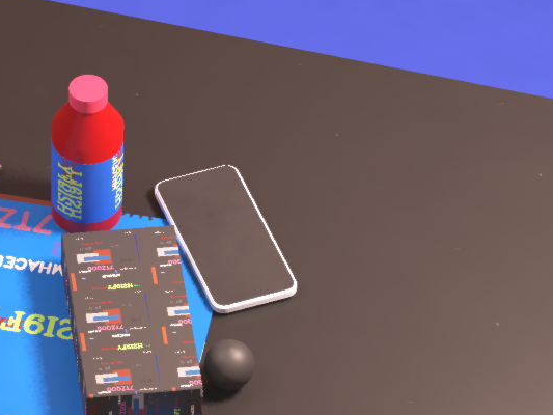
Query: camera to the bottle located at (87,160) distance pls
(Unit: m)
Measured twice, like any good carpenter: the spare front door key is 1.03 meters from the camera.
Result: Somewhere near 4.07 m.
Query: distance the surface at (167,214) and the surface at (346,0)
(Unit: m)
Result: It's about 1.21 m.
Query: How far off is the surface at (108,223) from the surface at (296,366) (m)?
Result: The distance is about 0.2 m.
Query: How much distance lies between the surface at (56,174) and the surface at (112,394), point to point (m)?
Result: My estimate is 0.22 m.
